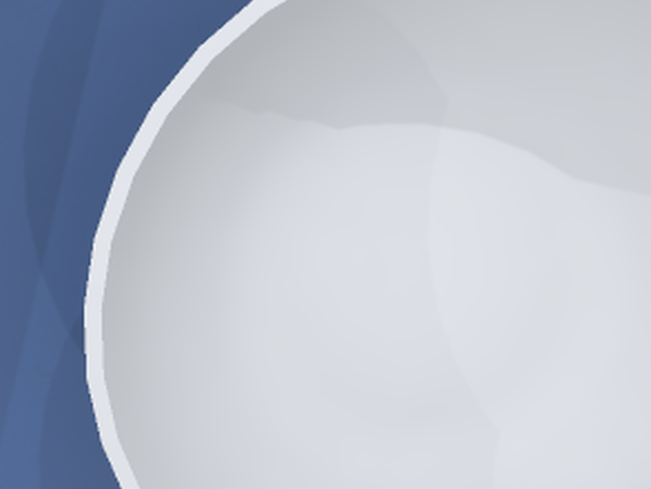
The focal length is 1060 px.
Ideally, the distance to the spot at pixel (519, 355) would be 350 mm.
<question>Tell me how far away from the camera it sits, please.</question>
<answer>240 mm</answer>
